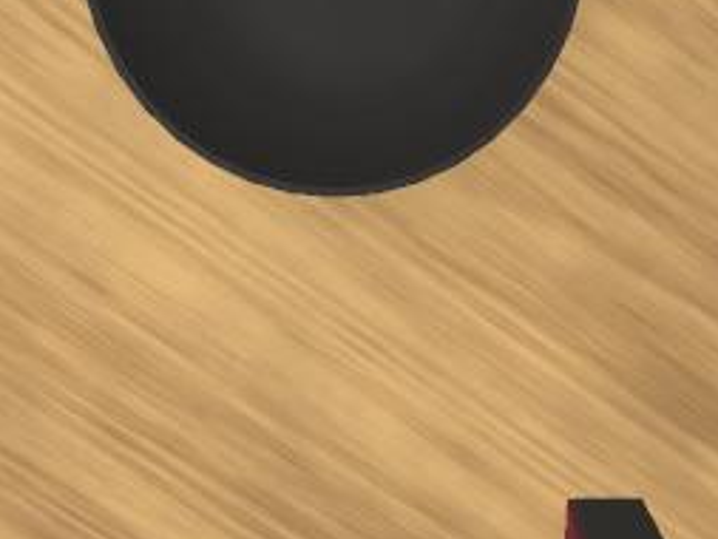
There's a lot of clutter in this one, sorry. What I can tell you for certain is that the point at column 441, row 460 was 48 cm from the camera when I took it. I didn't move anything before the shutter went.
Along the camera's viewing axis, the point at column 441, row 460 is 48 cm out.
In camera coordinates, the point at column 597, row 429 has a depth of 48 cm.
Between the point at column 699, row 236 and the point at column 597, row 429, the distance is 10 cm.
